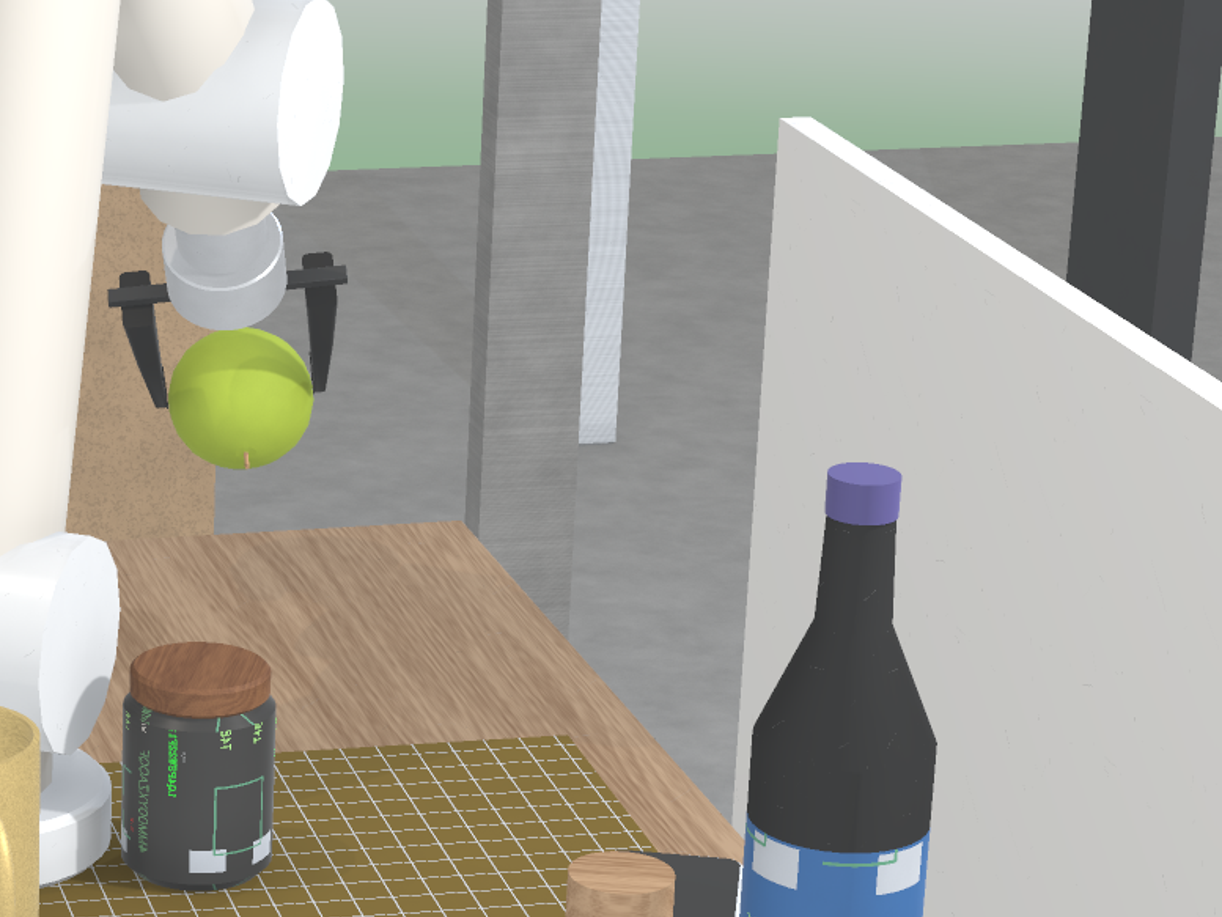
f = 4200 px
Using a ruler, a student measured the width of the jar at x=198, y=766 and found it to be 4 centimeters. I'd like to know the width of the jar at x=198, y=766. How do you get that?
Physical size ≈ 4.0 cm (your figure)
So the width is 4.0 cm.
